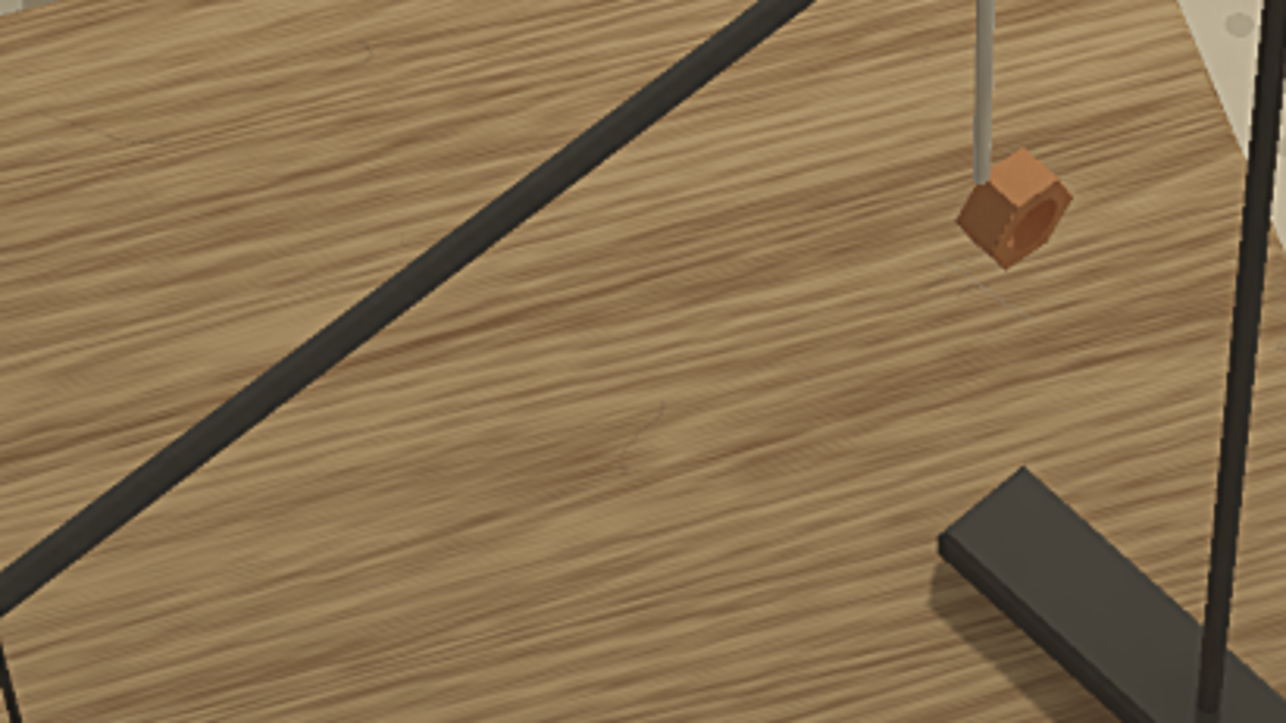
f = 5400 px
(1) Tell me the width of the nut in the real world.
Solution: 1.9 cm.
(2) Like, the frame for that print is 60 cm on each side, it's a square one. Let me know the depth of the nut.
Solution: 102.2 cm.
